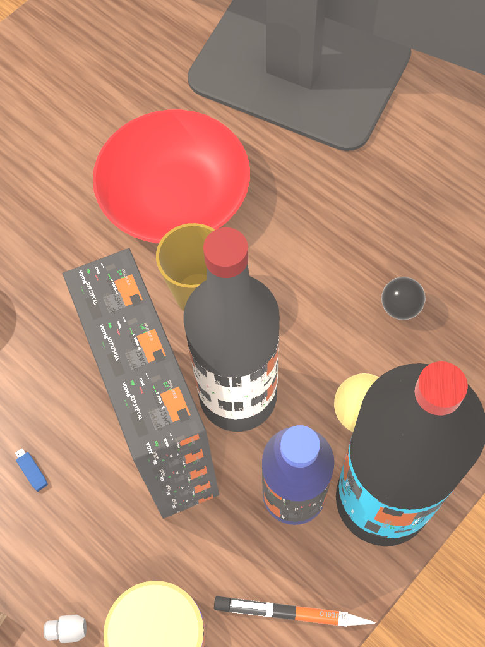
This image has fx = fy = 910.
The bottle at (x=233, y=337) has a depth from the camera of 68.7 centimeters.
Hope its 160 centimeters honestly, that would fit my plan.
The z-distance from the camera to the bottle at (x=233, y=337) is 68.7 centimeters.
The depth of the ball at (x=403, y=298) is 88.3 centimeters.
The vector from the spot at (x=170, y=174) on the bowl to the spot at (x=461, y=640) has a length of 109.9 centimeters.
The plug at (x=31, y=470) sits 85.7 centimeters from the camera.
